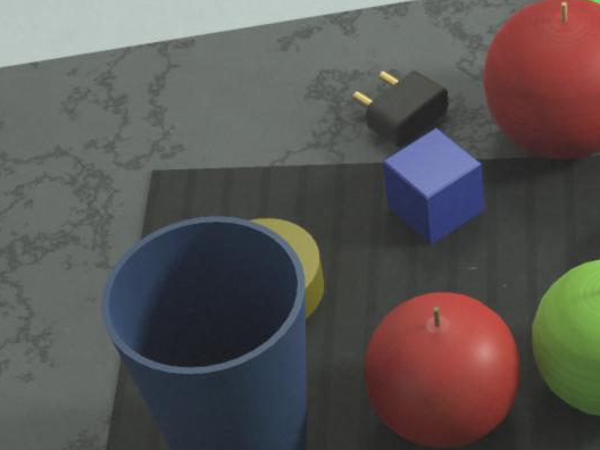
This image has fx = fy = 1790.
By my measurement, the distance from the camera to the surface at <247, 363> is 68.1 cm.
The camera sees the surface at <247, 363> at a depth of 68.1 cm.
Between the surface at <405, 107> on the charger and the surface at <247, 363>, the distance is 24.8 cm.
